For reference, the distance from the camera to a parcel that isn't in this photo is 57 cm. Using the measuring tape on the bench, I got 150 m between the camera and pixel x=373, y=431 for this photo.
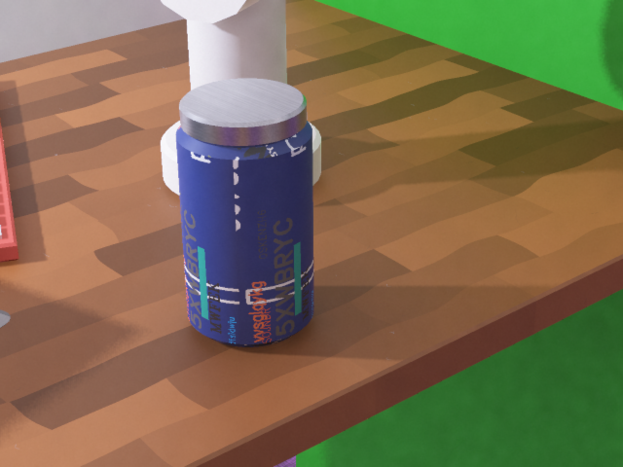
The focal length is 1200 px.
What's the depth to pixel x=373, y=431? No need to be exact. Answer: About 153 cm, going by the photo. Is 150 m a typo?
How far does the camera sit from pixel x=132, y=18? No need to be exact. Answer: 153 cm
